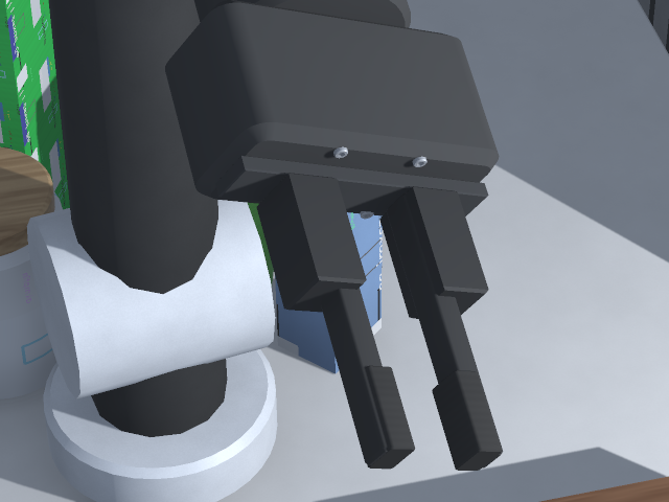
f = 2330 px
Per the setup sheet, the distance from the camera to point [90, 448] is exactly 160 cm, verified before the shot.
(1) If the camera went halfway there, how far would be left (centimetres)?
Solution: 80 cm
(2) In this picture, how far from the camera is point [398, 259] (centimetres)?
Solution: 108.9 cm
